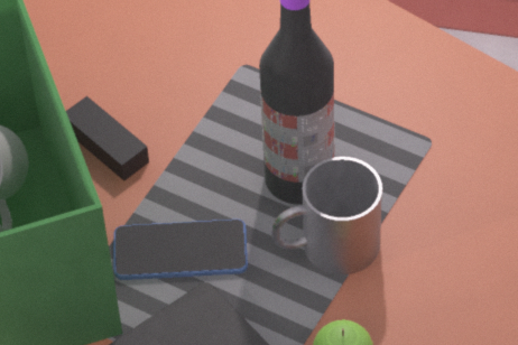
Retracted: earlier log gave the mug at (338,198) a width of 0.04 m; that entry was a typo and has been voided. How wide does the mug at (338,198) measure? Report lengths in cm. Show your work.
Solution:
Depth ~ 207.4 cm
Endpoints: (303, 194), (380, 236)
Apparent size = sqrt((380 - 303)**2 + (236 - 194)**2) = 88 px
Focal length ~ 2000 px
True size = depth * apparent size / focal length = 207.4 * 88 / 2000 = 9.1 cm
